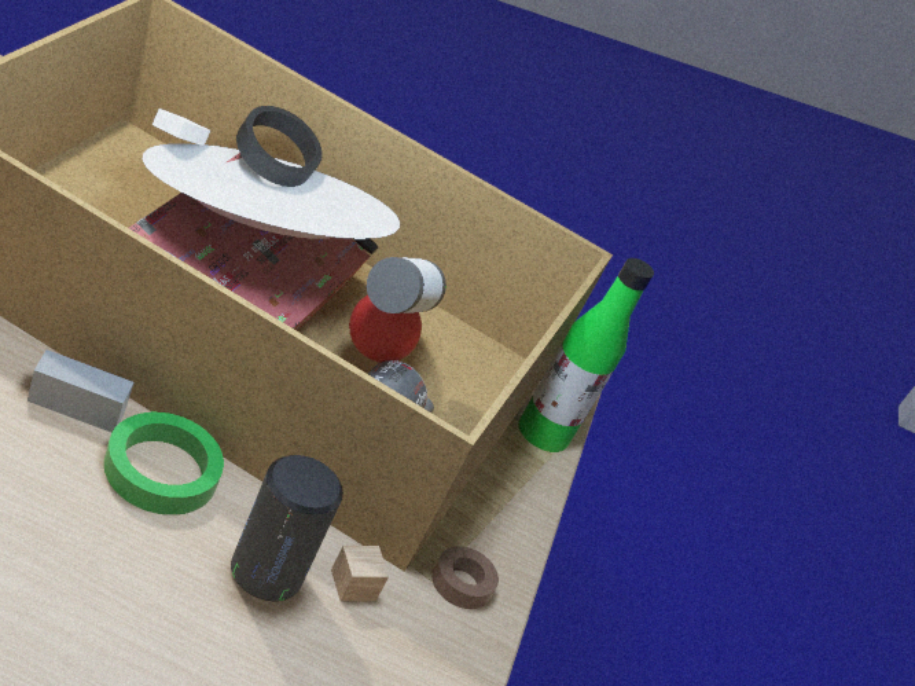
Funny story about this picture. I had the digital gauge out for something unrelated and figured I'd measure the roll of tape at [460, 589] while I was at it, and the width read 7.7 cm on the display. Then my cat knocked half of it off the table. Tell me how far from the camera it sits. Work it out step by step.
Actual size ≈ 7.7 cm (your figure)
Opposite edges: (437, 564), (494, 592)
Apparent size = √((494 − 437)² + (592 − 564)²) = 64 px
Focal length ≈ 1350 px
Distance = focal length × actual size / apparent size = 1350 × 7.7 / 64 = 162.4 cm
